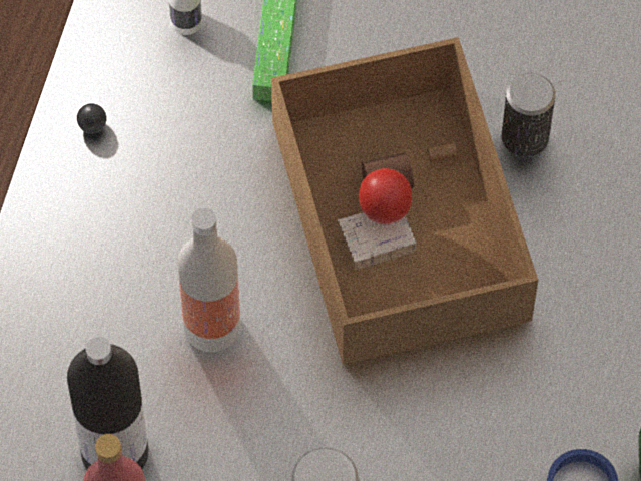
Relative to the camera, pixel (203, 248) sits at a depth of 11.3 feet.
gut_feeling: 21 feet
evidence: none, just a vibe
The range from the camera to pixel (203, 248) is 11.3 feet.
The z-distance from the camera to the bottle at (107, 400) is 11 feet.
